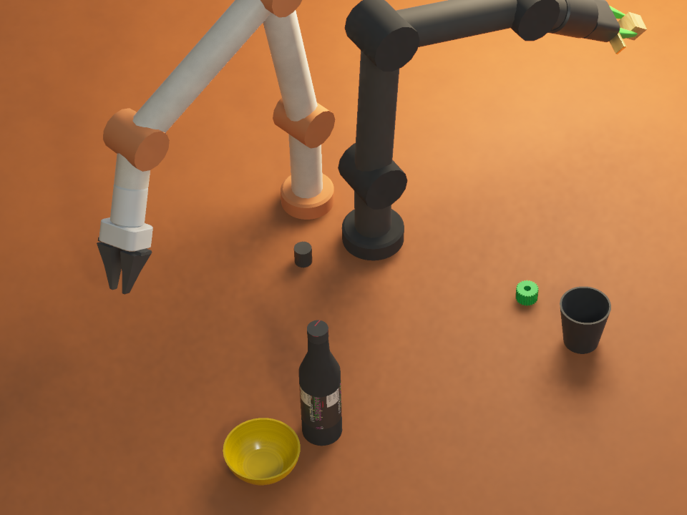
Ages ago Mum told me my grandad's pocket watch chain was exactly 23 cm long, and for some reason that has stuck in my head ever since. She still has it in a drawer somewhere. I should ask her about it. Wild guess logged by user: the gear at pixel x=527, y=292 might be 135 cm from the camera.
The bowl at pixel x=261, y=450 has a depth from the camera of 254 cm.
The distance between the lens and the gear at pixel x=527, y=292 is 272 cm.
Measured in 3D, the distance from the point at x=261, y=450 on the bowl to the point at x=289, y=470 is 8 cm.
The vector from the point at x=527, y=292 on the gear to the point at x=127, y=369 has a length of 64 cm.
